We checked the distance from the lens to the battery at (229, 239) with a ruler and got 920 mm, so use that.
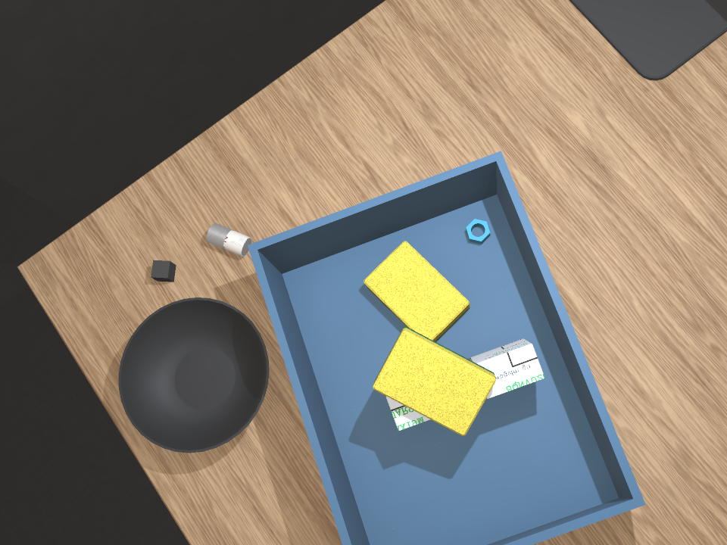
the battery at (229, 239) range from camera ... 920 mm
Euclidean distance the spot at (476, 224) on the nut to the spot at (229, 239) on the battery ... 248 mm
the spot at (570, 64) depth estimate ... 932 mm
